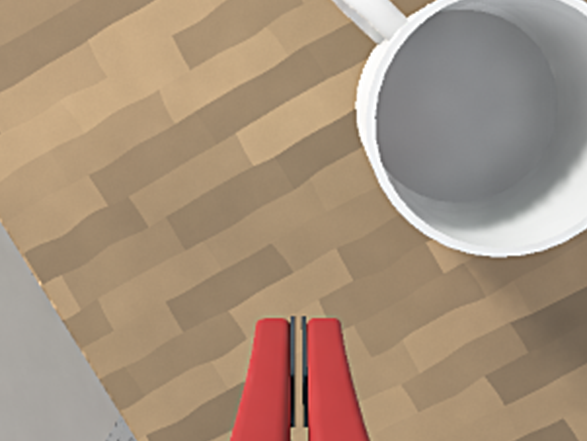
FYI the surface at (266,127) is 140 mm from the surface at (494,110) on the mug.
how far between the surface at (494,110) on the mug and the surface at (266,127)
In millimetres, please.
It's 140 mm, as stated.
